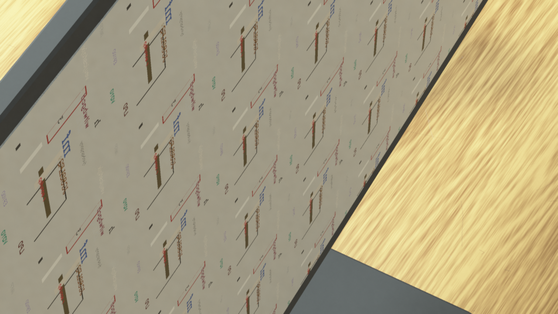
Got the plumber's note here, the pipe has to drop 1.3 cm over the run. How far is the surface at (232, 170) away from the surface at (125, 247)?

about 8.1 cm

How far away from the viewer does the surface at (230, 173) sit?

about 65 cm

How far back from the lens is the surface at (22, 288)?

about 51.5 cm

